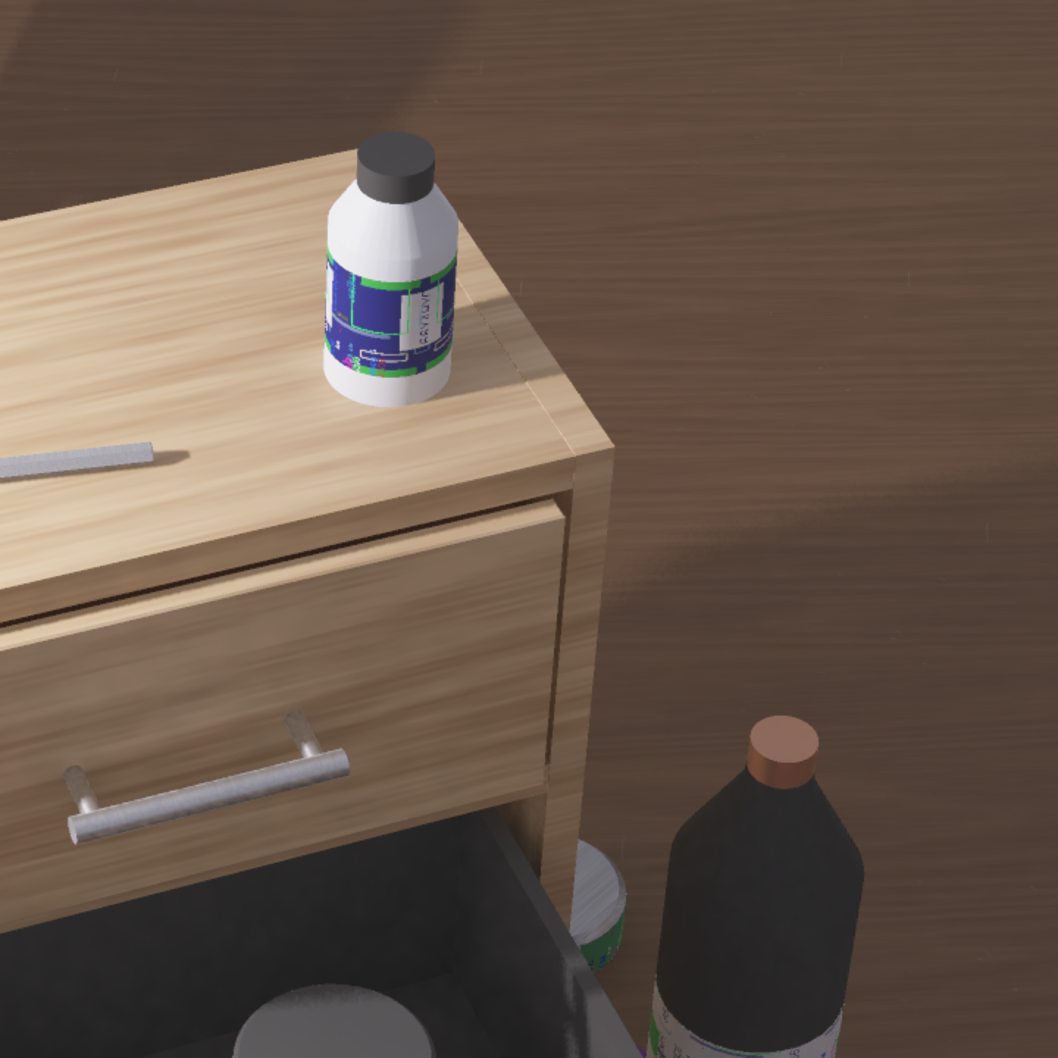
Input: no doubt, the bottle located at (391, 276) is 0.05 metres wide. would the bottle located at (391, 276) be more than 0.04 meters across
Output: yes
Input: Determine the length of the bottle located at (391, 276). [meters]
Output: 0.11 meters
